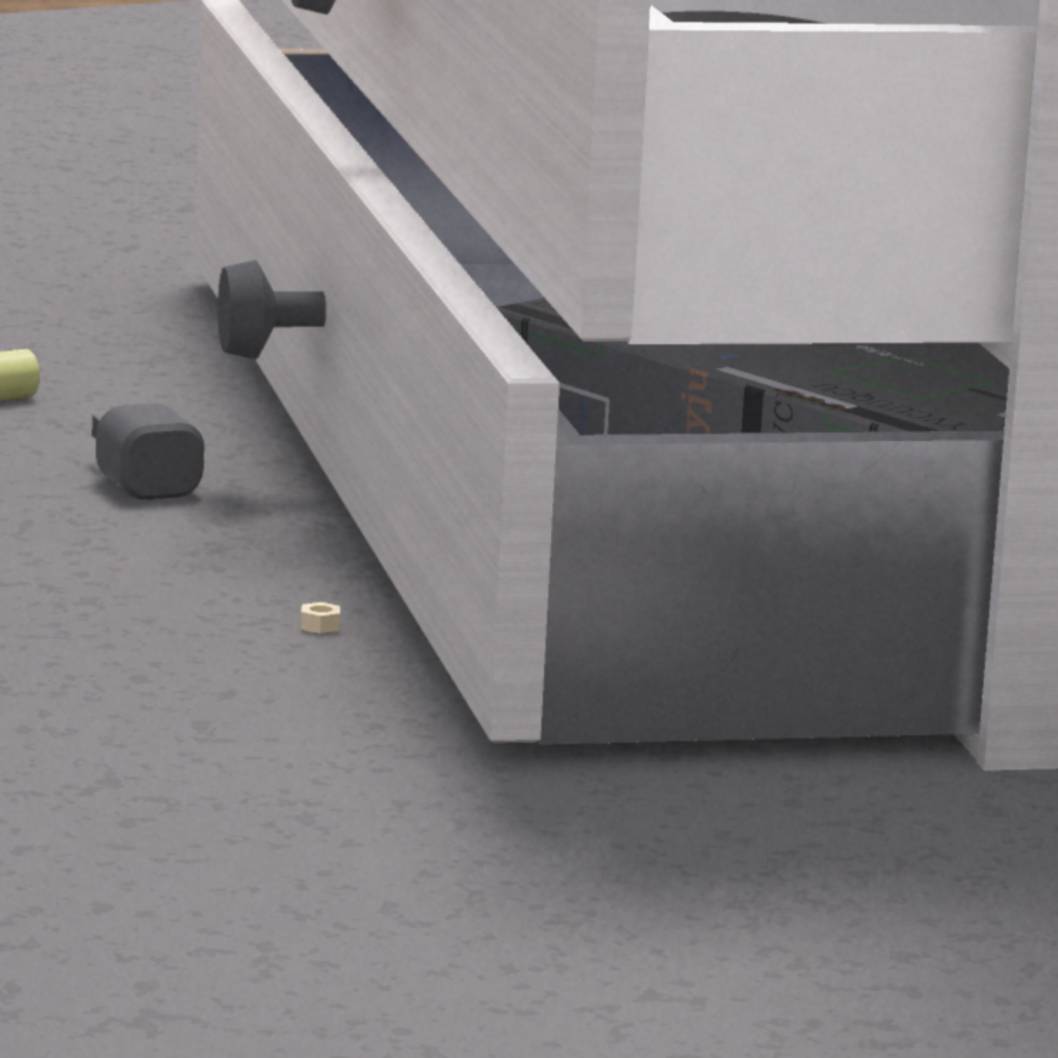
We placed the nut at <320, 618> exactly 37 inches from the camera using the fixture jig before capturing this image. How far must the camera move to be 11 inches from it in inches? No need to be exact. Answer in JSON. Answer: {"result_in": 26}
